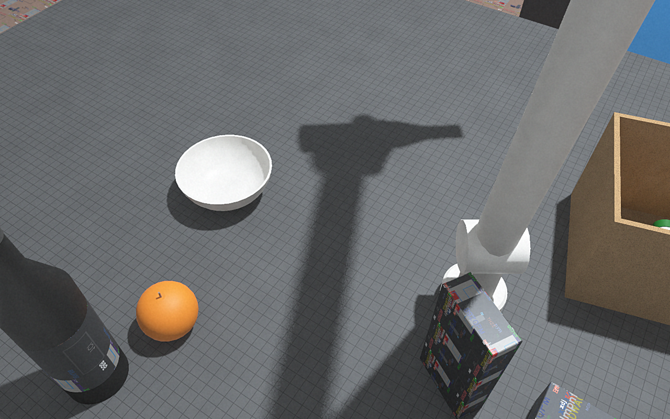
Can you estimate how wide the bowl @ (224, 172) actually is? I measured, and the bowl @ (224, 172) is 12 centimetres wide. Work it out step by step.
True size = 12.0 cm (as stated)
No estimate is needed, so the answer is 12.0 cm.
